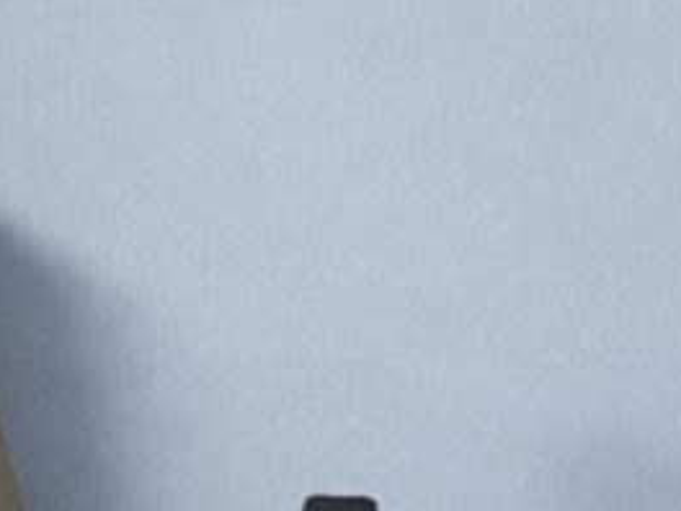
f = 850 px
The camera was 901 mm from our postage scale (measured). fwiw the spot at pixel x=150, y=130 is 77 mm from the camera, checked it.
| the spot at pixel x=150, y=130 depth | 77 mm |
